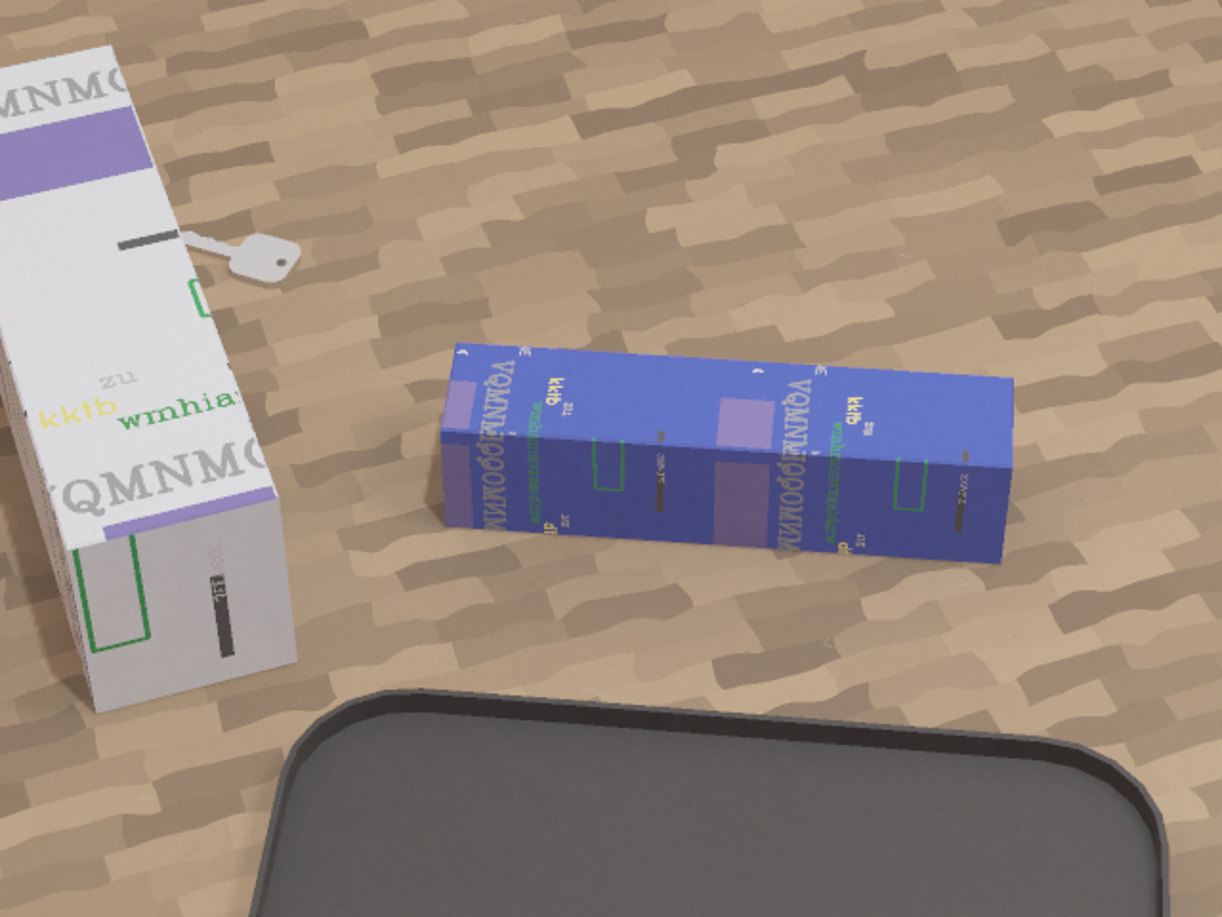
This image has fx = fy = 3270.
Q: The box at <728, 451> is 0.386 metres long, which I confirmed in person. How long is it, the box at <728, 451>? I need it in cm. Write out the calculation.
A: True size: about 38.6 cm, as given
Answer: 38.6 cm
